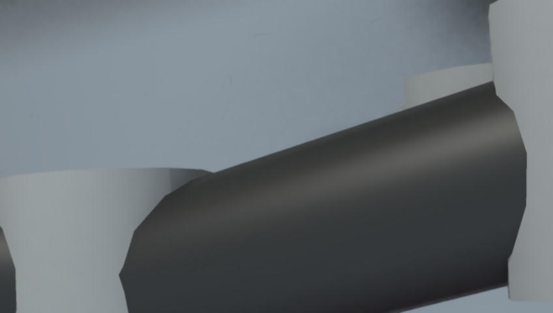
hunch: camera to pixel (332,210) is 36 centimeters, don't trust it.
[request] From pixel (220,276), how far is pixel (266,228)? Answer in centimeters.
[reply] Taking depth into account, pixel (220,276) and pixel (266,228) are 3 centimeters apart.
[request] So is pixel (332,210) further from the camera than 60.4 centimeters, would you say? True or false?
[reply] False
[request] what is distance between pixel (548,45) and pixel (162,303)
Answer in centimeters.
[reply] Measured in 3D, the distance from pixel (548,45) to pixel (162,303) is 19.6 centimeters.
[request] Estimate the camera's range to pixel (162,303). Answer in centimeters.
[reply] The distance from the camera to pixel (162,303) is 47 centimeters.
